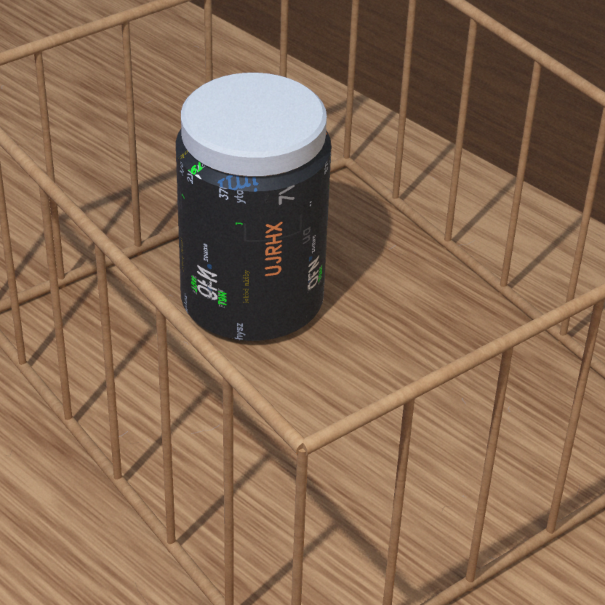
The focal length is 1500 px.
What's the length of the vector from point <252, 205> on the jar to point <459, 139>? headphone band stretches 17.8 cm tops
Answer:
14 cm
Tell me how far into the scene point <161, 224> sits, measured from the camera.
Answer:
87.3 cm
